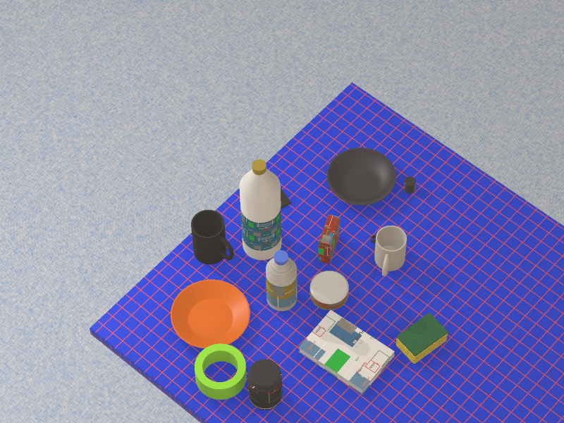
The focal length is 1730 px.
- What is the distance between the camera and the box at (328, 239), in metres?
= 3.8
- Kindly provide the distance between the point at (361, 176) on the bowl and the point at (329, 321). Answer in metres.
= 0.4
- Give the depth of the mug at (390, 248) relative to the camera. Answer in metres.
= 3.88
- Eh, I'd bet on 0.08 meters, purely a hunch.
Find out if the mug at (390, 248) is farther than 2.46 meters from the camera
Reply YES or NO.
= YES
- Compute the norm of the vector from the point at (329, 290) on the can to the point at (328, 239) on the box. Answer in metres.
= 0.11
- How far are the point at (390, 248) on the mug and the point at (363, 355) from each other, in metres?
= 0.29
